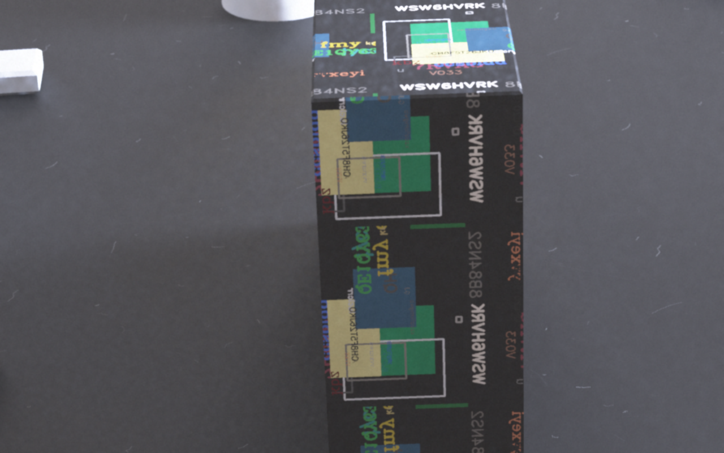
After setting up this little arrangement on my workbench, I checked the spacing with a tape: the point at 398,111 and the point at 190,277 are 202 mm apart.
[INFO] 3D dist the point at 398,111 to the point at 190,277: 202 mm
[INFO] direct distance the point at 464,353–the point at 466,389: 10 mm
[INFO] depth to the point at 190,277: 690 mm
